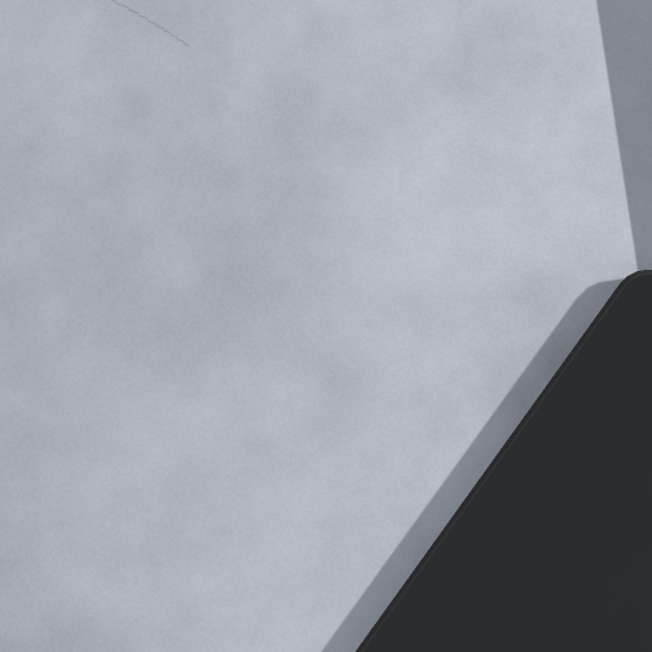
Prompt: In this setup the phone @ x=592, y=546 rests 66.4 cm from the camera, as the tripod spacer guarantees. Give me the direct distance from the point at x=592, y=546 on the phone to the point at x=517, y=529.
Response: 2.3 cm

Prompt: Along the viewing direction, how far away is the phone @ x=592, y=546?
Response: 66.4 cm

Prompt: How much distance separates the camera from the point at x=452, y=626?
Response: 66 cm

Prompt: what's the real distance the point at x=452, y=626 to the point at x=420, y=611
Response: 1 cm

